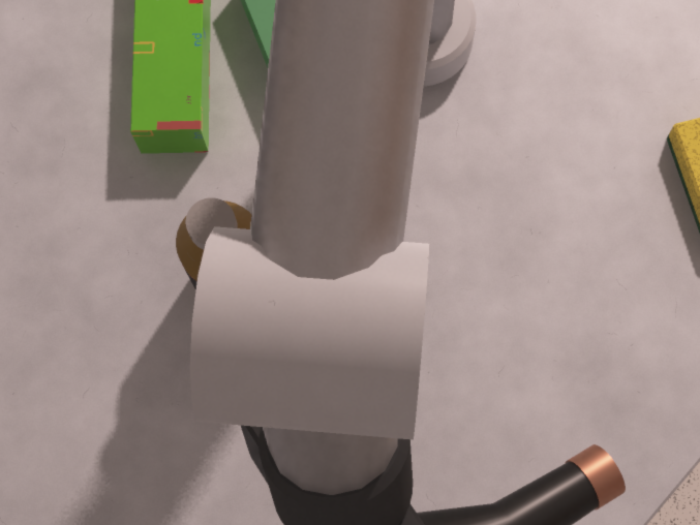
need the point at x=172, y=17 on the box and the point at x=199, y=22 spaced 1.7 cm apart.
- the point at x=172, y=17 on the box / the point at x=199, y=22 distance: 2 cm
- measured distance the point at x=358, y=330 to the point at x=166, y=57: 55.9 cm
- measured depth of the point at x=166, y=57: 86.7 cm
